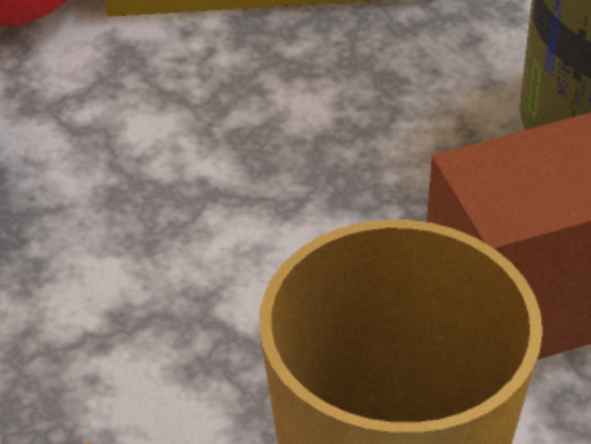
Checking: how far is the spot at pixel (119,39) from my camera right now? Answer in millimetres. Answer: 772
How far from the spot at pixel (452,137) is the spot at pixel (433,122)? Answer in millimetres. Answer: 10
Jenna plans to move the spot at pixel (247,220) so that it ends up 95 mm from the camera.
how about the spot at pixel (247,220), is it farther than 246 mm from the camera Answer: yes
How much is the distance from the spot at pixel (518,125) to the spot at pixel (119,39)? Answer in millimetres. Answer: 149
